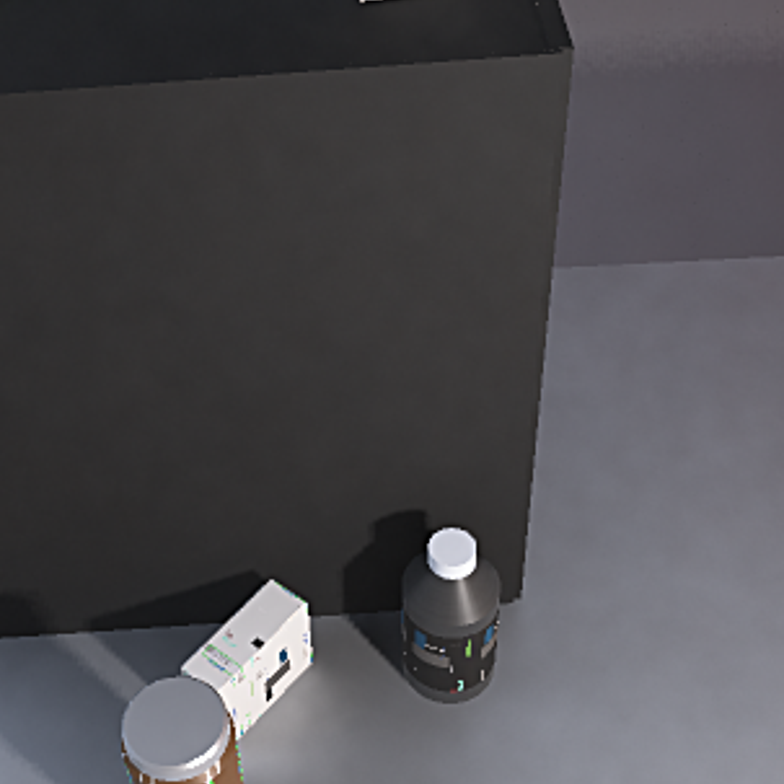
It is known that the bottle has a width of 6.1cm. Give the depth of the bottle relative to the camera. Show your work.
Real span ≈ 6.1 cm, as given
Opposite edges: (402, 615), (498, 615)
Span in the image = 498 − 402 = 96 px
Focal length ≈ 1430 px
Depth = focal length × real span ÷ span in the image = 1430 × 6.1 ÷ 96 = 90.9 cm
